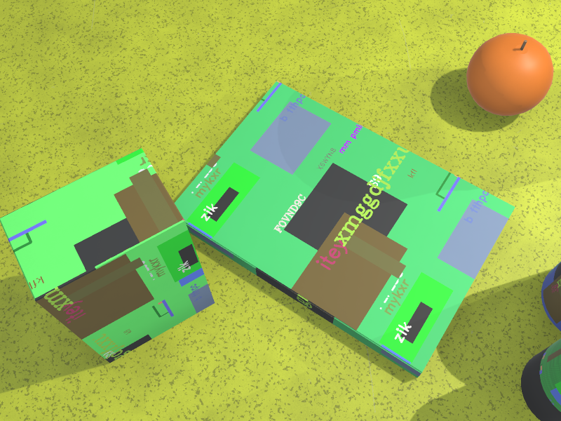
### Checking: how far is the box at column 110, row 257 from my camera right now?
13.7 in

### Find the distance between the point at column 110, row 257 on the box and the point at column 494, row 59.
14.6 in

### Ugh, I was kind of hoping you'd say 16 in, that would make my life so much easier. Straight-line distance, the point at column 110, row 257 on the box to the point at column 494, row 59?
14.6 in

